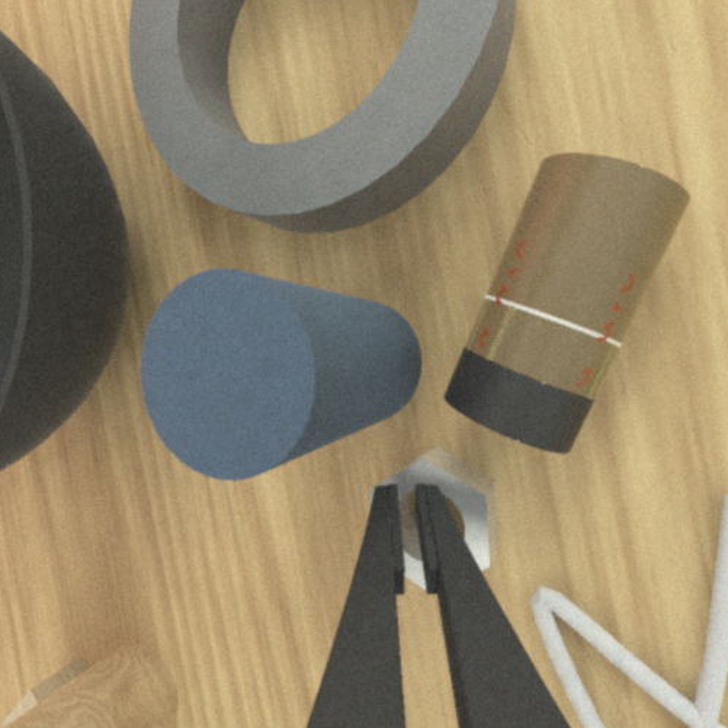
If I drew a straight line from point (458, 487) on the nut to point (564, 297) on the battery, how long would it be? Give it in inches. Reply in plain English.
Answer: Taking depth into account, point (458, 487) on the nut and point (564, 297) on the battery are 2.2 inches apart.
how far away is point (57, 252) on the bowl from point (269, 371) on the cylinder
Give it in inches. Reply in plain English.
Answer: The segment joining point (269, 371) on the cylinder and point (57, 252) on the bowl has a length of 3 inches.
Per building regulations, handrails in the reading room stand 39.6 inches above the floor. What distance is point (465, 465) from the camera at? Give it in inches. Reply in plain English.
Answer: In camera coordinates, point (465, 465) has a depth of 5.5 inches.
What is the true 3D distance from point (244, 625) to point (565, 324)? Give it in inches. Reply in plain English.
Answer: The distance from point (244, 625) to point (565, 324) is 6 inches.
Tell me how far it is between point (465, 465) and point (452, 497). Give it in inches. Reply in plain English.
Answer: As the crow flies, point (465, 465) to point (452, 497) is 0.6 inches.
